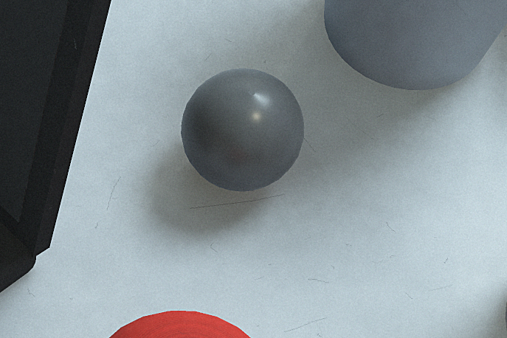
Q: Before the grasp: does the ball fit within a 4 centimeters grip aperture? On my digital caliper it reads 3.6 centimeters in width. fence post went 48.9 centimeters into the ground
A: yes
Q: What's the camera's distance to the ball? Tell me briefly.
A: Depth: 55.5 centimeters.
